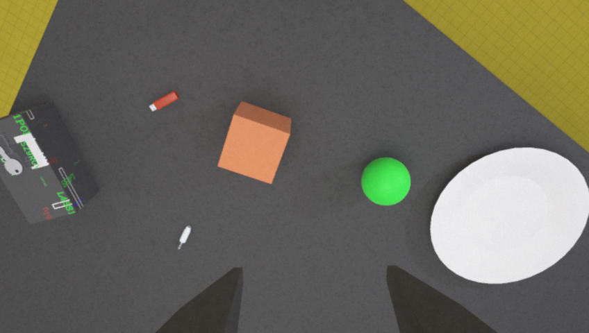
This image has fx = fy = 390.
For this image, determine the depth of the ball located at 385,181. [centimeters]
Approximately 43.8 centimeters.
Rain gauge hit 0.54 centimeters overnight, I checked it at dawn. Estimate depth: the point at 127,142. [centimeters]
Approximately 48 centimeters.
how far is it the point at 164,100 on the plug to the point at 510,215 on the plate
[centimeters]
Approximately 45.6 centimeters.
